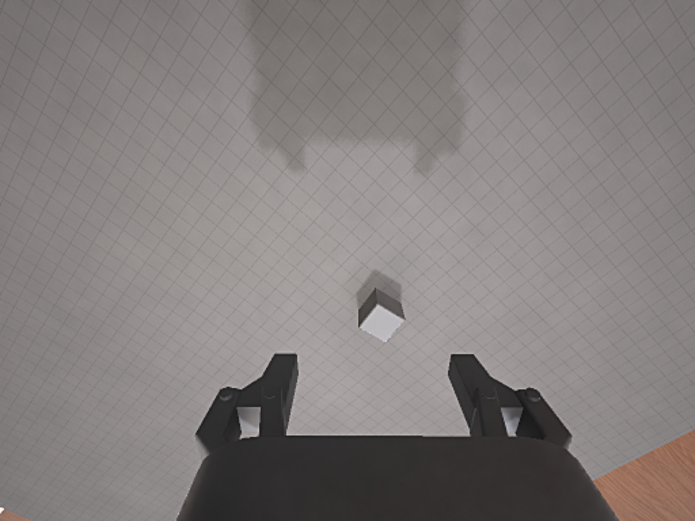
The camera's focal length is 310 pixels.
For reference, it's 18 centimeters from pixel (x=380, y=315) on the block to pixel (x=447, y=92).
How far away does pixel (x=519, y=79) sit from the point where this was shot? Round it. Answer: 22 centimeters.
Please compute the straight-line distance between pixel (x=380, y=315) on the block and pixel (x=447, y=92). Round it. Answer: 18 centimeters.
